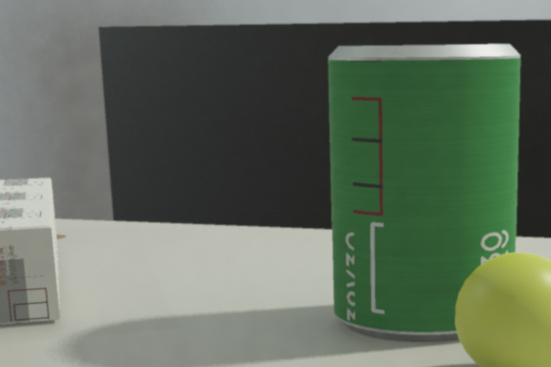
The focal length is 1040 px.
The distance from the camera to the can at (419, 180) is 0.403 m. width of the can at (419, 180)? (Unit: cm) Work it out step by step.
Depth = 40.3 cm (your figure)
Endpoints: (332, 193), (516, 193)
Span in pixels = 516 − 332 = 184 px
Real span = depth × span in pixels / focal length = 40.3 × 184 / 1040 = 7.1 cm
